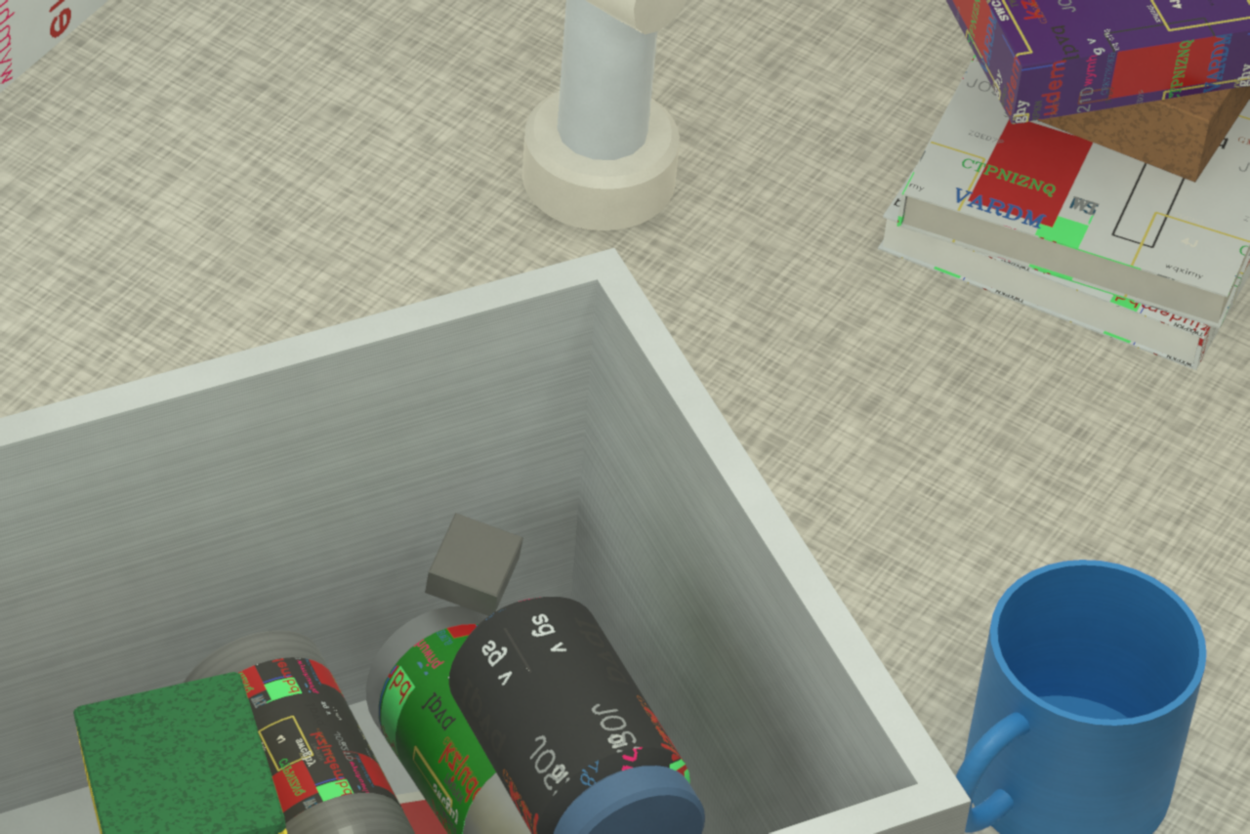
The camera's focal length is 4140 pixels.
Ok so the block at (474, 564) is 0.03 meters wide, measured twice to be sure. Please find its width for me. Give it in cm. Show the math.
True size ≈ 3.0 cm (from the question)
Answer: 3.0 cm
